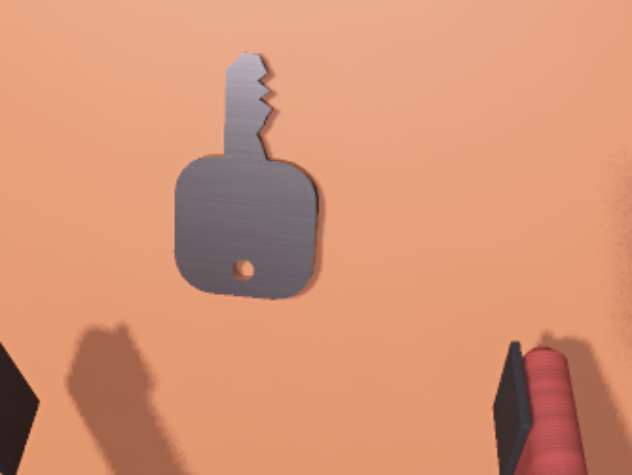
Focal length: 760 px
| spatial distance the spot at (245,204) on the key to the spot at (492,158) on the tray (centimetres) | 4.4 |
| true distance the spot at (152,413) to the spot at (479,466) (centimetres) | 6.5 |
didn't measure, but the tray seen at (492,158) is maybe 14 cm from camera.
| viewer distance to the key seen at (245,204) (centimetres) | 13.7 |
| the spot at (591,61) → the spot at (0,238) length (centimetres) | 11.3 |
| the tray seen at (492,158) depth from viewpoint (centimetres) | 13.1 |
